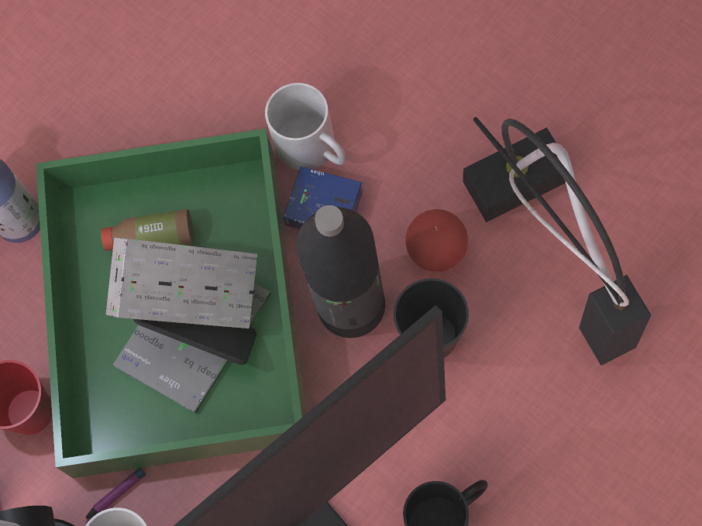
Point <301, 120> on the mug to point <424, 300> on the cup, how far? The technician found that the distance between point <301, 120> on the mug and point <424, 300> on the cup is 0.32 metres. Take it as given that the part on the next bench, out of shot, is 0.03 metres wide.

0.32 metres.

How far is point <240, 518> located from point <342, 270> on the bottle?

Roughly 0.32 metres.

